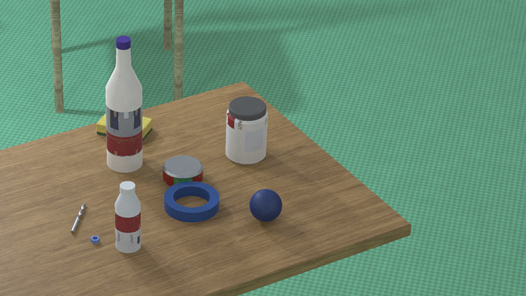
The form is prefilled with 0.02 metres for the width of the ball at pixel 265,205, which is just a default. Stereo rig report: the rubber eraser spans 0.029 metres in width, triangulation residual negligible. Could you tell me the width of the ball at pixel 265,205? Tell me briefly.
Close to 0.07 metres.
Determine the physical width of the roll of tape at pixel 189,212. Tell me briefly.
Maybe 0.11 metres.
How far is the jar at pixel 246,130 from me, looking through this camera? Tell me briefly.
3.28 metres, roughly.
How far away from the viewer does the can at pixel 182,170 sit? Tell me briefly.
3.25 metres or so.
